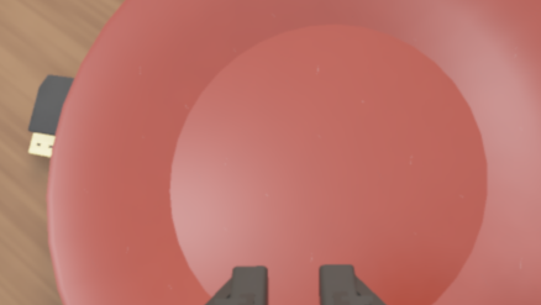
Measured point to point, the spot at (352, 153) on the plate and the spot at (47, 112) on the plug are 13 centimetres apart.
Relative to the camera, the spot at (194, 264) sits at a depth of 22 centimetres.
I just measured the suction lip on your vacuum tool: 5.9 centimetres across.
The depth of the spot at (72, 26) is 27 centimetres.
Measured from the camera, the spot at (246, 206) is 22 centimetres away.
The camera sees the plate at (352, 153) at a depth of 21 centimetres.
